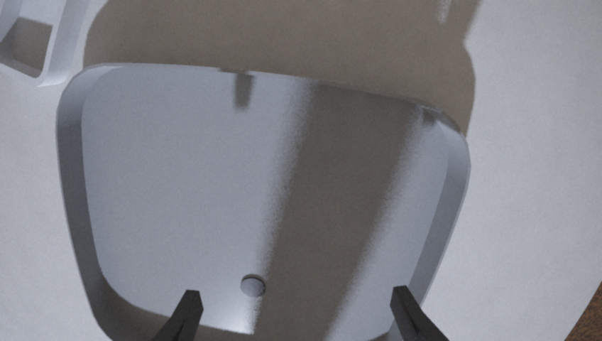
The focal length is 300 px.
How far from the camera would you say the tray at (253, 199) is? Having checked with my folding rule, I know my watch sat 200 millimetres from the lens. 202 millimetres.
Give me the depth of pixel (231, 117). 186 millimetres.
